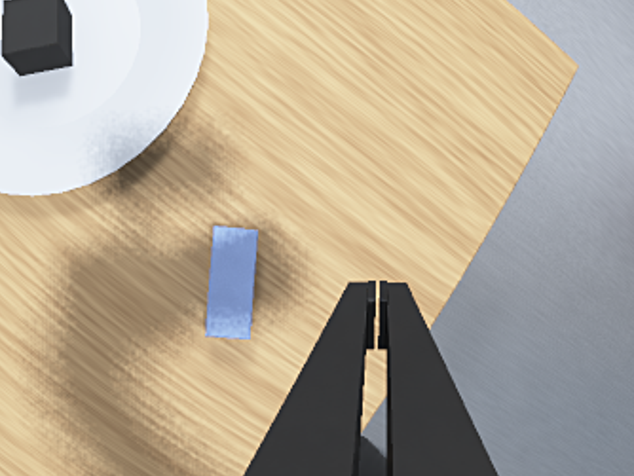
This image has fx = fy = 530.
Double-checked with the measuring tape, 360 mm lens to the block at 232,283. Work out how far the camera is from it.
The stated value is 360 mm.
